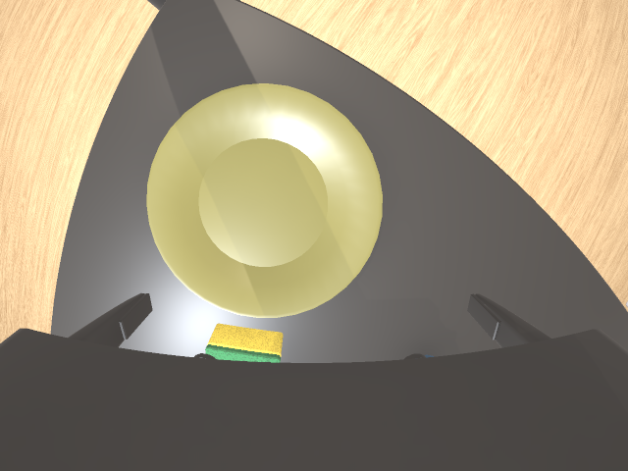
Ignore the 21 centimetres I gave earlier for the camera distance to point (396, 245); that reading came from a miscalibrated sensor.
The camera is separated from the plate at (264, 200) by 24 centimetres.
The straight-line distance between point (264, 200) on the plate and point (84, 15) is 140 centimetres.
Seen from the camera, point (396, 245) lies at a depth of 26 centimetres.
